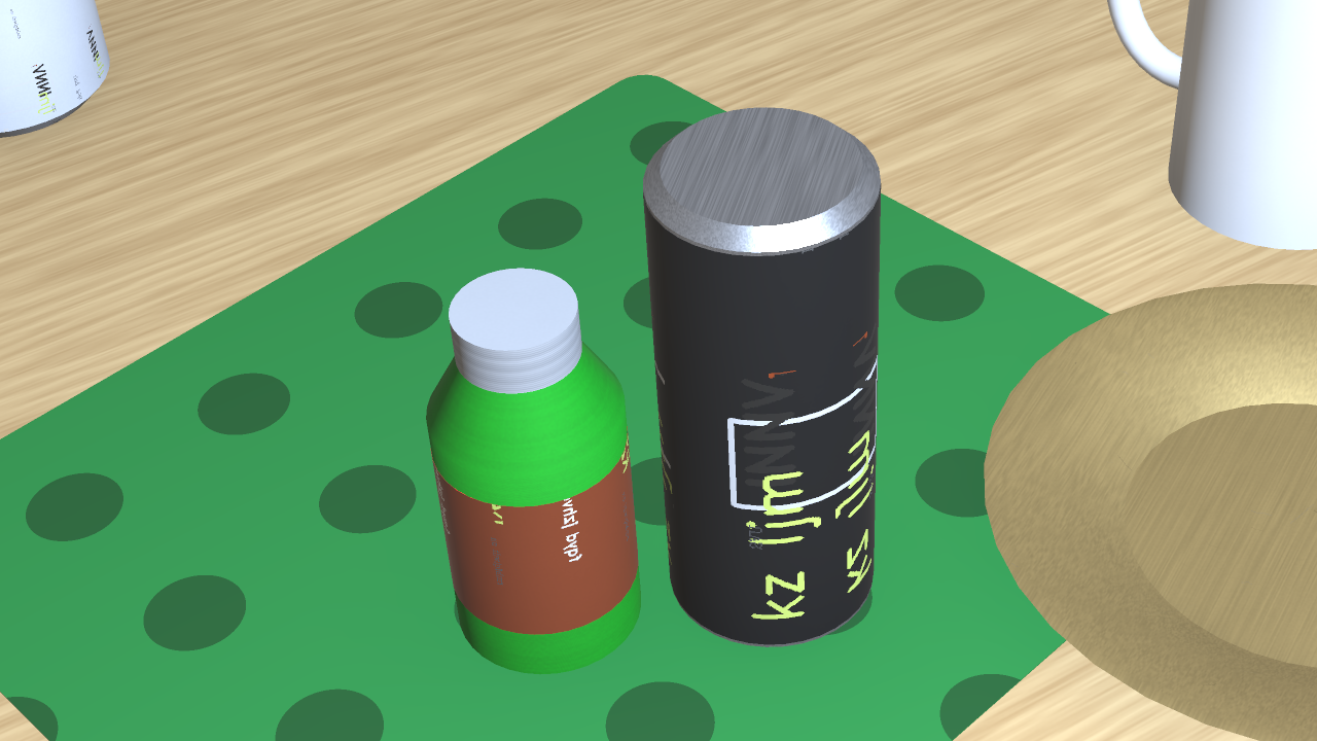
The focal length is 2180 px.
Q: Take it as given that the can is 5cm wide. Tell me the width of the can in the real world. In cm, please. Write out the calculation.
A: Physical size = 5.0 cm (given)
There's nothing to calculate: the width is 5.0 cm.
